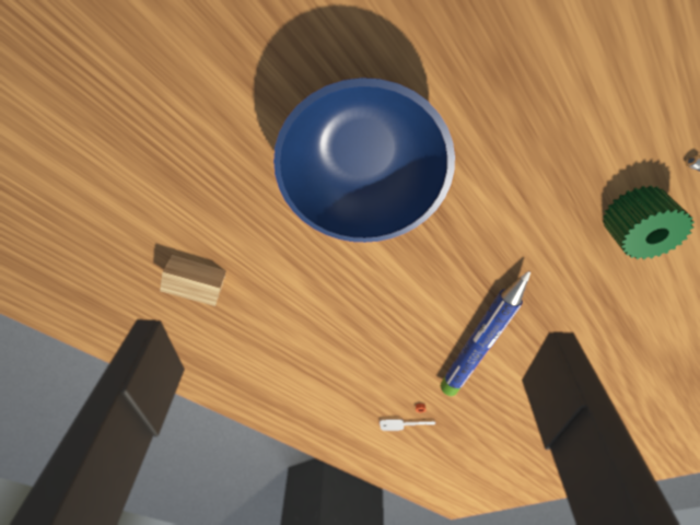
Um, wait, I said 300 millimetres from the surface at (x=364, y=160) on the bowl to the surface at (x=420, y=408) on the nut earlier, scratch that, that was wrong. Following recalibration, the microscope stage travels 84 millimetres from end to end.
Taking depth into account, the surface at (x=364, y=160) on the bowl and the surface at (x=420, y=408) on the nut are 270 millimetres apart.
